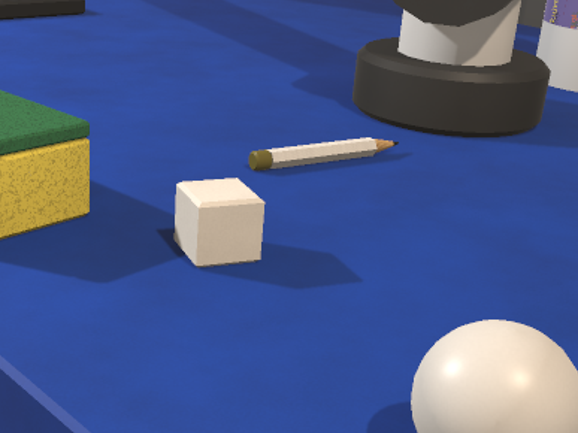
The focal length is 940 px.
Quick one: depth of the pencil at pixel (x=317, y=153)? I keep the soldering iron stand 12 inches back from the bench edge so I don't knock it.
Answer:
It's 17.9 inches away.
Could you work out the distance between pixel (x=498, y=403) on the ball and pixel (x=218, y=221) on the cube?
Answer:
That's roughly 5.7 inches.
